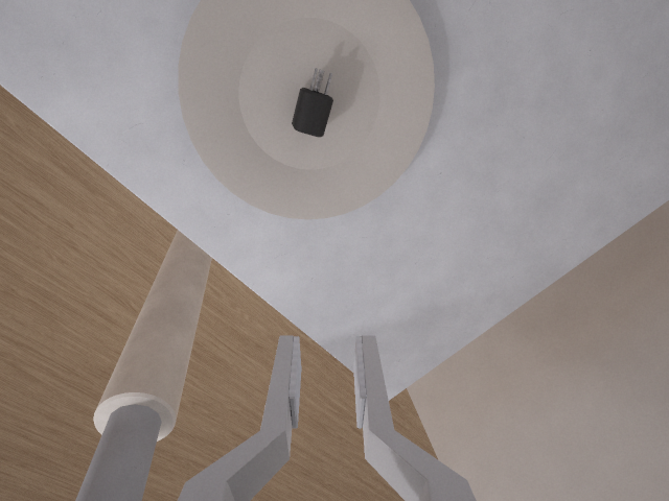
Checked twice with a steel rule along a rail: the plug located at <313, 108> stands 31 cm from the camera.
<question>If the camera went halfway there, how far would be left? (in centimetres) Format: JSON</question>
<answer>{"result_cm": 15.5}</answer>
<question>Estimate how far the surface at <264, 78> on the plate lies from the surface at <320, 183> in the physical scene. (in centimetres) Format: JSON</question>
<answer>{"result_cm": 10.2}</answer>
